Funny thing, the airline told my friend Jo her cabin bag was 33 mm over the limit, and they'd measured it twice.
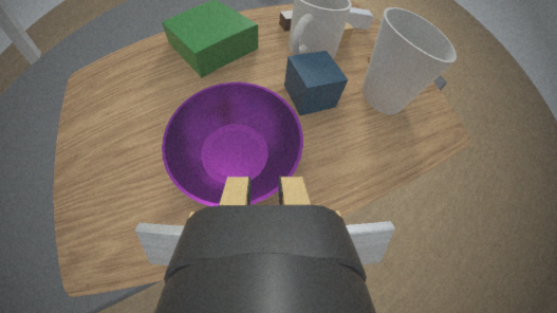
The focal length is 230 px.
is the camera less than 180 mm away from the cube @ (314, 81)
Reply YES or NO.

NO.

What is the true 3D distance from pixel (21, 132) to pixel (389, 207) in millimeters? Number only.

1236

